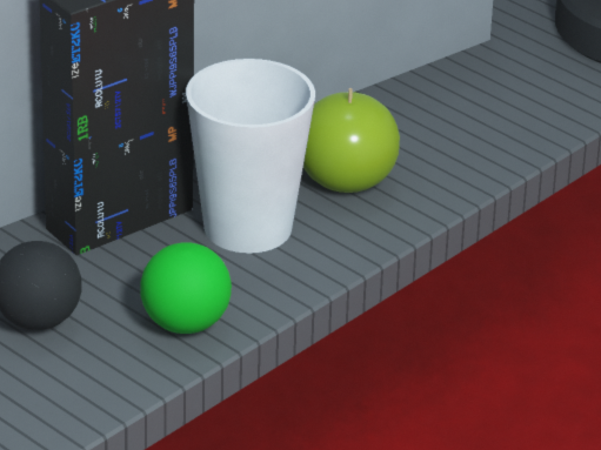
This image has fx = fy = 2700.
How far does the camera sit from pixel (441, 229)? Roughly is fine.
The camera is 1.8 m from pixel (441, 229).

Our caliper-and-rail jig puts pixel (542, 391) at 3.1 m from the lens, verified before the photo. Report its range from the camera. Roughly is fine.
That's 3.1 m.

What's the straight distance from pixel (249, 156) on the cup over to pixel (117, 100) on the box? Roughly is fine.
Straight line: 0.1 m.

